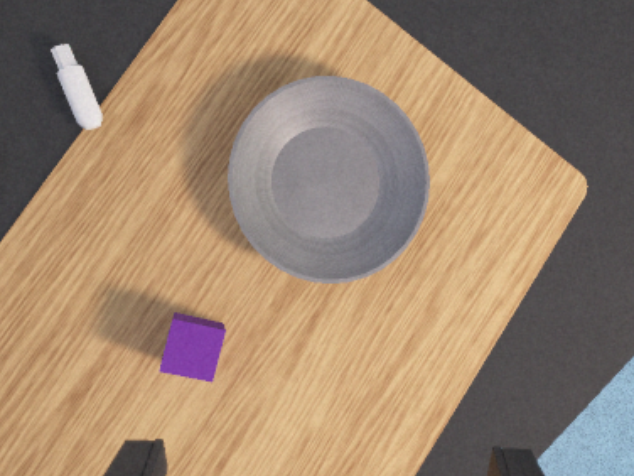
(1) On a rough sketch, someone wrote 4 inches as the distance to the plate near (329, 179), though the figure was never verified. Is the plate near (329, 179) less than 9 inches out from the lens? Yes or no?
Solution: no
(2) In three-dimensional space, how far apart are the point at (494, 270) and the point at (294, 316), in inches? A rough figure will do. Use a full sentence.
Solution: A string stretched from the point at (494, 270) to the point at (294, 316) would measure 7 inches.
